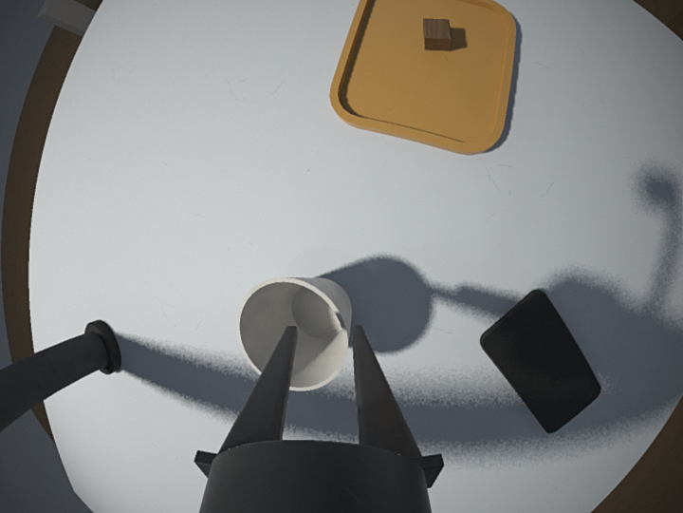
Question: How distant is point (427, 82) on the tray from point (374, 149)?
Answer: 8.1 cm

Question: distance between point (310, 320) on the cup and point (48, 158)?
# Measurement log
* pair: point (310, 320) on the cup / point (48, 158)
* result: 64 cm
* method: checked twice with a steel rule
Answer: 64 cm

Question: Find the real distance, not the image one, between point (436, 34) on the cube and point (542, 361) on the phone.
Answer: 30.4 cm

